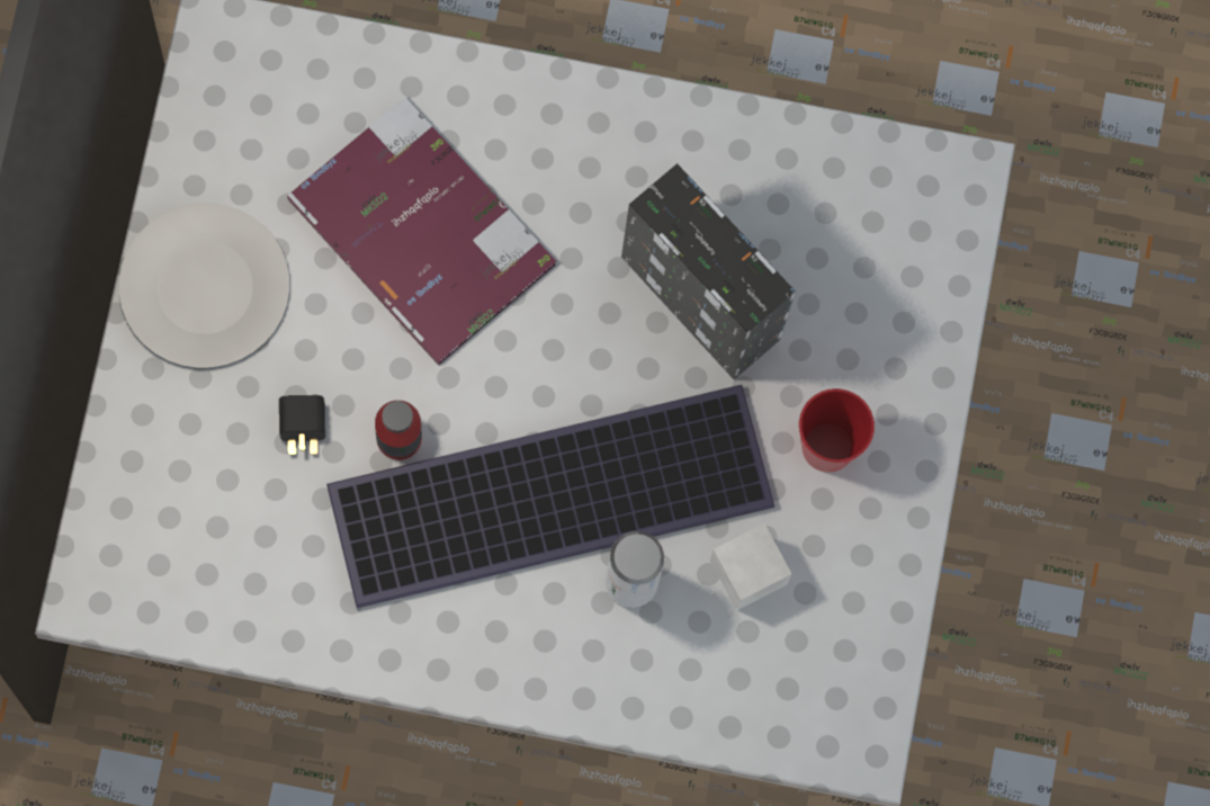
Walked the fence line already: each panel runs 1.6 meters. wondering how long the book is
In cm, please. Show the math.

Depth ≈ 395.0 cm
Opposite edges: (346, 146), (498, 314)
Size in pixels = √((498 - 346)² + (314 - 146)²) = 227 px
Focal length ≈ 3860 px
Real size = depth · size in pixels / focal length = 395.0 · 227 / 3860 = 23.2 cm
